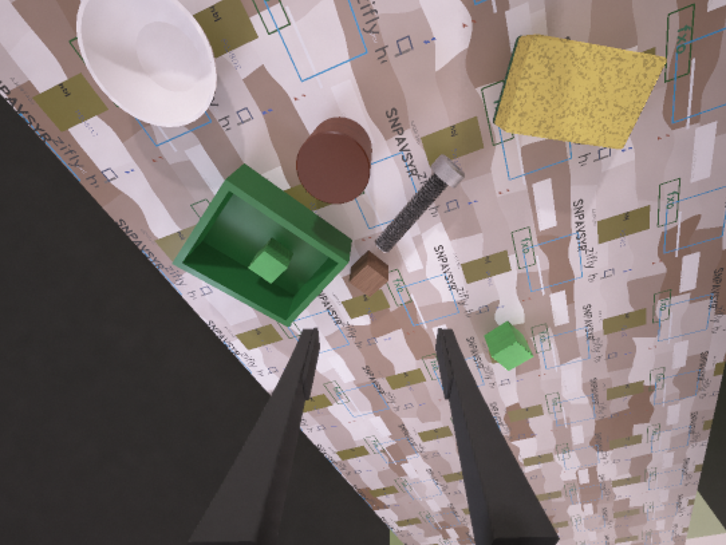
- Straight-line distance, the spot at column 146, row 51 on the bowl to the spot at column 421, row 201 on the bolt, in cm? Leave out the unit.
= 25.8
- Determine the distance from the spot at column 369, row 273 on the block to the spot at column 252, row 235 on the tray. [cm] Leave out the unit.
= 13.2
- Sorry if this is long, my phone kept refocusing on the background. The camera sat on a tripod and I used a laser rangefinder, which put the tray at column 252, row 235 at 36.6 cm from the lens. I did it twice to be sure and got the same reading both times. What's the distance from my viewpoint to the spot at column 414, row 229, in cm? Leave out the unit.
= 35.6
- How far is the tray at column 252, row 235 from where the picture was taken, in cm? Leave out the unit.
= 36.6
